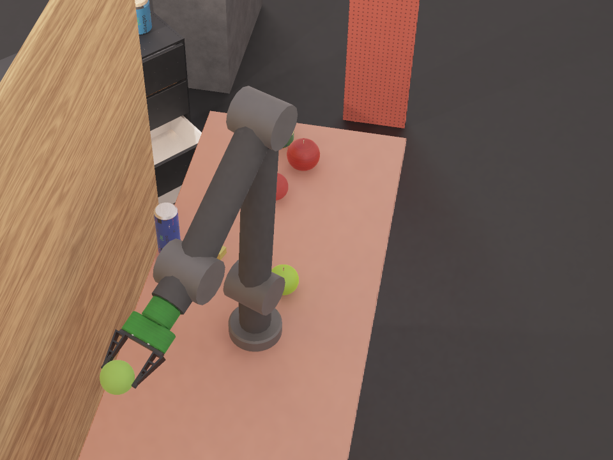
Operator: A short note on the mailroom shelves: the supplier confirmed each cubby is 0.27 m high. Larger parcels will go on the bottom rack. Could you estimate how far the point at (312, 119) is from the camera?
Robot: The z-distance from the camera to the point at (312, 119) is 4.19 m.
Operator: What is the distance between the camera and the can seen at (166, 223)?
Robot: The scene depth at the can seen at (166, 223) is 2.38 m.
